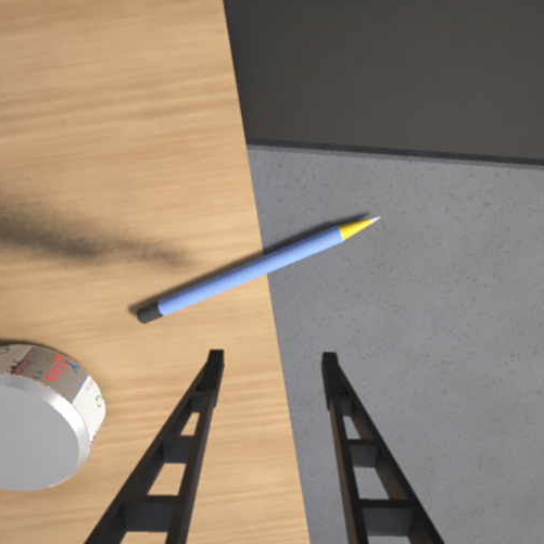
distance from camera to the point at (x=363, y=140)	99.9 cm.
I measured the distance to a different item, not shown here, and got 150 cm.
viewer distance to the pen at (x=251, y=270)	23.2 cm.
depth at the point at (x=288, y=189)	22.4 cm.
